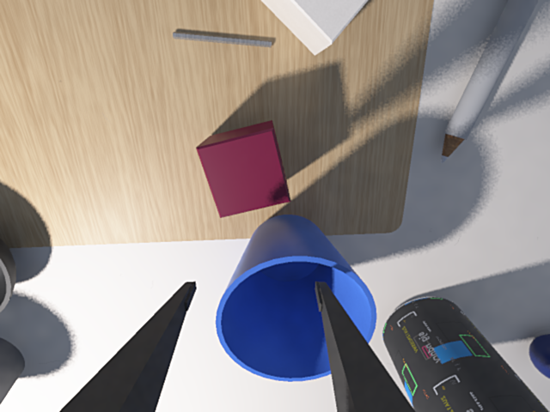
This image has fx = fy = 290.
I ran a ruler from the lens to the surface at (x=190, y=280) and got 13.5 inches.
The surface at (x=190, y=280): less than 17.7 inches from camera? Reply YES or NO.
YES.

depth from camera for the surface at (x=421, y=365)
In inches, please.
11.5 inches.

